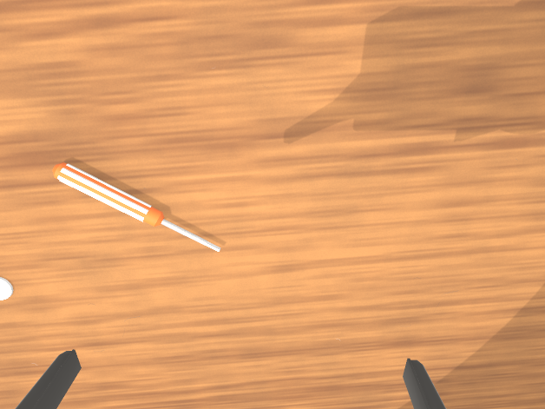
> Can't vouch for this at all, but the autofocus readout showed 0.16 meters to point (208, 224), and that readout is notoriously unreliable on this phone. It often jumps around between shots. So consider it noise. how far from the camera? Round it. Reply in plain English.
Roughly 0.22 meters from the viewpoint.
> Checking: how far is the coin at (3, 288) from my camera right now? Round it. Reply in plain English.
Roughly 0.23 meters from the viewpoint.
